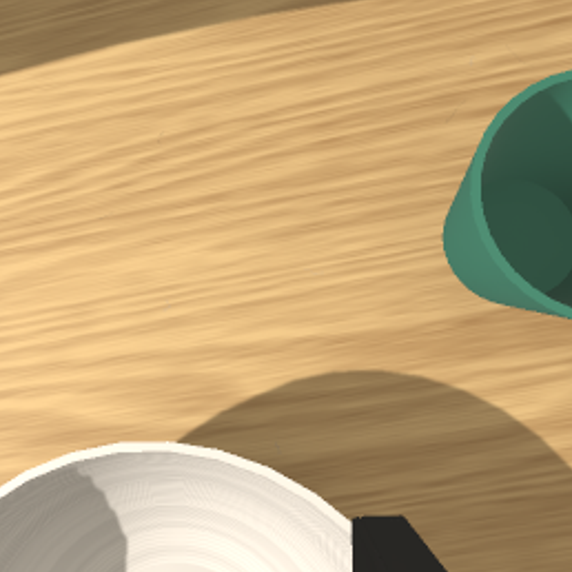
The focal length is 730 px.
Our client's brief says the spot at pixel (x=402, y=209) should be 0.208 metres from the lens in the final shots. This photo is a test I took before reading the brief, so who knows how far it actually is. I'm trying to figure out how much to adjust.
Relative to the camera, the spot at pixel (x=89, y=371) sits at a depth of 0.318 metres.
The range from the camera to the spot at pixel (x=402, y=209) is 0.329 metres.
